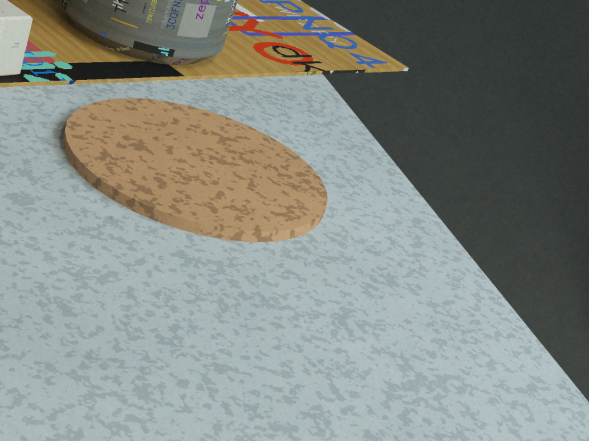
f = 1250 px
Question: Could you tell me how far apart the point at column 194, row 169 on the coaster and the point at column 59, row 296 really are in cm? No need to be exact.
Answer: about 10 centimeters

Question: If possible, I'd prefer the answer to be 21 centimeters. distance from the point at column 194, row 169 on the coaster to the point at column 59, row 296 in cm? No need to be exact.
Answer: about 10 centimeters

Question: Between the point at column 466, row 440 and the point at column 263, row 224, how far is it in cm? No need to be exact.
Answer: about 11 centimeters

